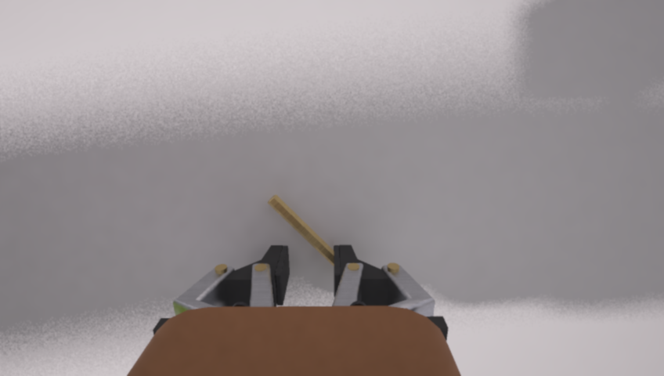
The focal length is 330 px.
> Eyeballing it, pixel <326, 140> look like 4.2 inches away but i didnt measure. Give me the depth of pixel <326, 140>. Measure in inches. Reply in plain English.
About 5.7 inches from the camera.
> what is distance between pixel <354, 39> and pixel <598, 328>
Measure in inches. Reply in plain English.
Just about 8.1 inches.
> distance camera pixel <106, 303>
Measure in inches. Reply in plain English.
Its depth is about 5.7 inches.
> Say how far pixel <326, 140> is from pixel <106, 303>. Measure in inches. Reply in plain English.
4.7 inches
